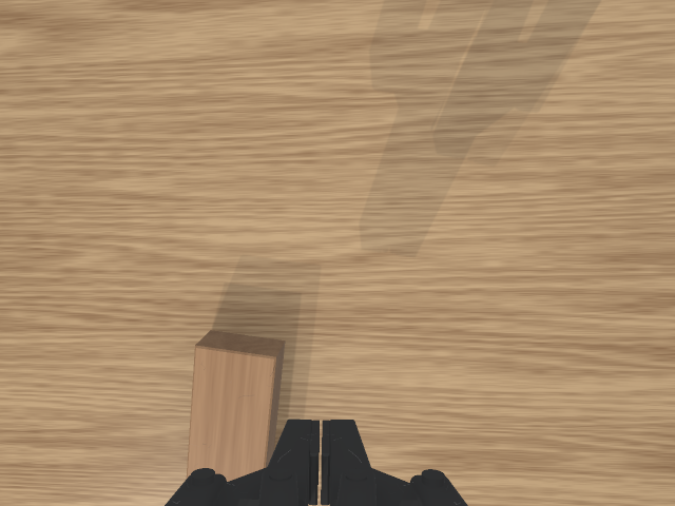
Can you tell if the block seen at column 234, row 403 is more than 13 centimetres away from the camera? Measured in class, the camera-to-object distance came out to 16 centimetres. Yep
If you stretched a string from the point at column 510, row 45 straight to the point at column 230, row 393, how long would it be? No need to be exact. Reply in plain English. Measured in 3D, the distance from the point at column 510, row 45 to the point at column 230, row 393 is 14 centimetres.
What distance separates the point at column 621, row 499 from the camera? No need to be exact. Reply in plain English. Along the camera's viewing axis, the point at column 621, row 499 is 17 centimetres out.
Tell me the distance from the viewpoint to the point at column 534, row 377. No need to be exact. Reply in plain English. The distance between the lens and the point at column 534, row 377 is 17 centimetres.
